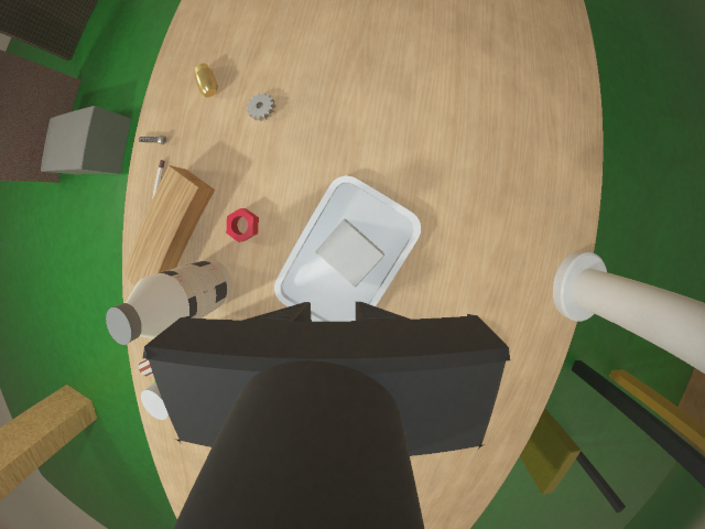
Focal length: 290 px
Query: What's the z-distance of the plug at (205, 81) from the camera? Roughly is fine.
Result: Maybe 27 cm.
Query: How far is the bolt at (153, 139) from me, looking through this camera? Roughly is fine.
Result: Approximately 29 cm.
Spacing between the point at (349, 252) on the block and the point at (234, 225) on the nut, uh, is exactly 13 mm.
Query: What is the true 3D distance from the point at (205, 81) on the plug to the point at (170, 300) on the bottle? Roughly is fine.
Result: About 25 cm apart.
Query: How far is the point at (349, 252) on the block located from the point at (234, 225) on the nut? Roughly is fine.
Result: That 13 mm doesn't fit this picture. I'd estimate 13 cm.
